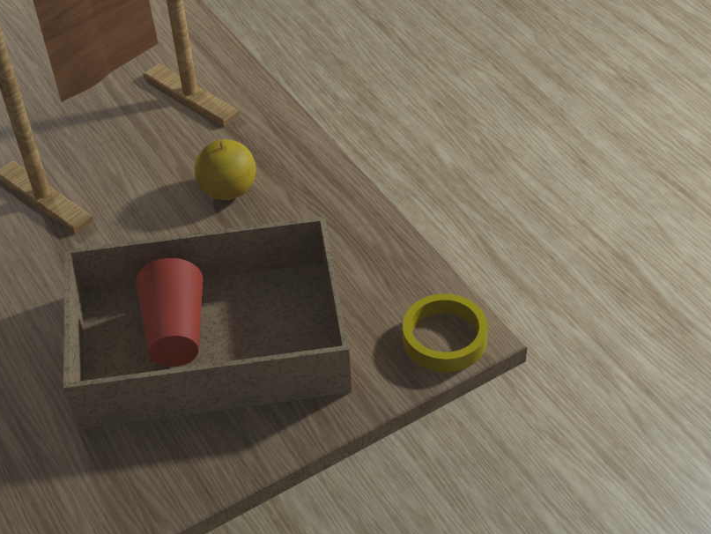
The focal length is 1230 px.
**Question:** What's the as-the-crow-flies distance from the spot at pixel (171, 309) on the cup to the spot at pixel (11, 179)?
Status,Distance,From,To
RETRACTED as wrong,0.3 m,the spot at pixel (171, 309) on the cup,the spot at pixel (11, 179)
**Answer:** 0.37 m.

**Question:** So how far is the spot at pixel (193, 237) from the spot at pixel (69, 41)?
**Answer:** 0.28 m.

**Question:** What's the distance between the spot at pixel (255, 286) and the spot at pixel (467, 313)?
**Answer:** 0.25 m.

